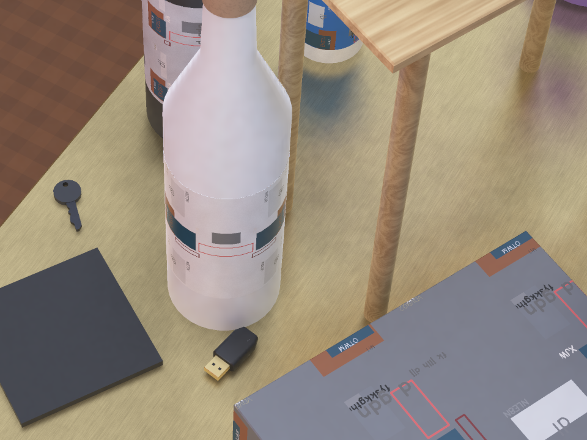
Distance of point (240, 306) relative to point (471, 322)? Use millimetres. 152 mm
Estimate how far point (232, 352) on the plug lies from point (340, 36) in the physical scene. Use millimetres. 267 mm
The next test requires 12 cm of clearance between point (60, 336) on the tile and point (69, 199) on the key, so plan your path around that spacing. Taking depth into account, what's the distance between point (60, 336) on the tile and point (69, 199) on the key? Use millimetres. 111 mm
